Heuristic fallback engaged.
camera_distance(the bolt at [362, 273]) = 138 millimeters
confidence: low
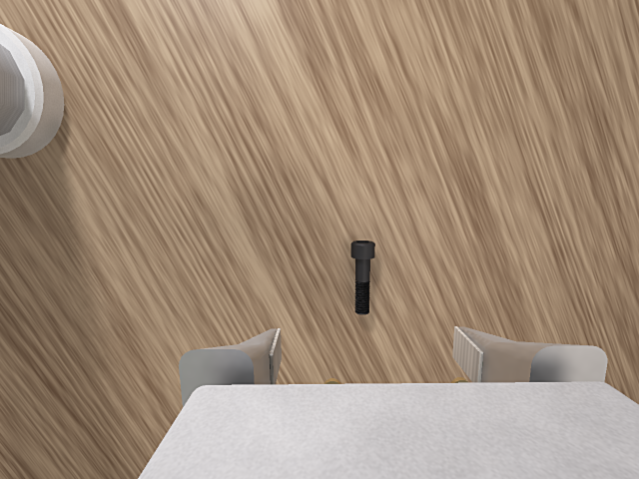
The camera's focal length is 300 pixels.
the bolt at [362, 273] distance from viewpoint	230 millimeters
